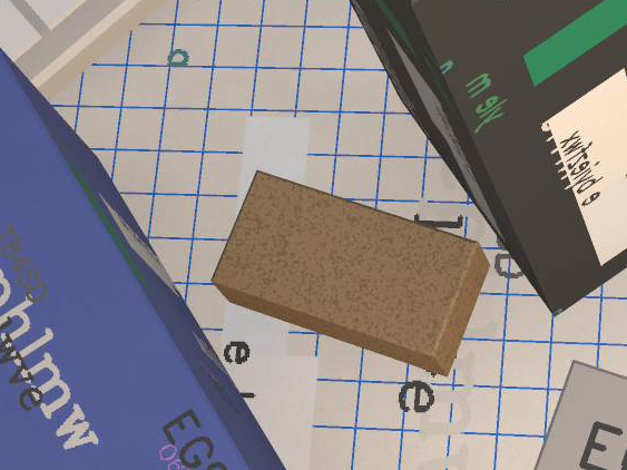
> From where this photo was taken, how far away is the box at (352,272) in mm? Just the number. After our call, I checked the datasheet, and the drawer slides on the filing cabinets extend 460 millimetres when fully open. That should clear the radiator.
641
